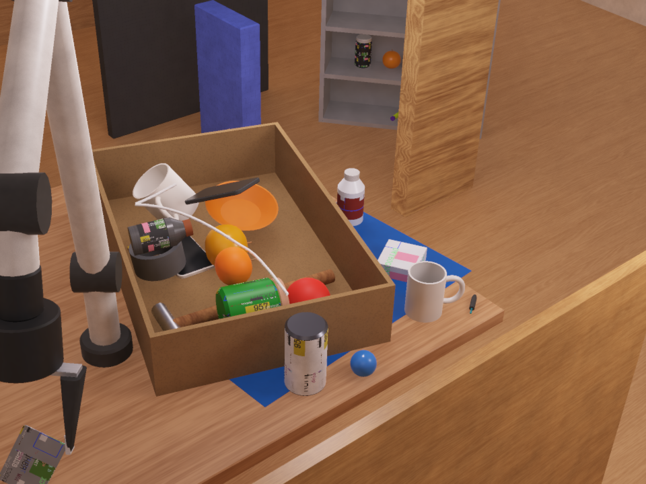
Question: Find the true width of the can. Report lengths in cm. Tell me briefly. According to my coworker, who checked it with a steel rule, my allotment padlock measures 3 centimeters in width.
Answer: 6 centimeters or so.

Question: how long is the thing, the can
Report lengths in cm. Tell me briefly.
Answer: Somewhere around 13 centimeters.

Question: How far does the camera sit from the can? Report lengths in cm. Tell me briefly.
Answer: Somewhere near 139 centimeters.

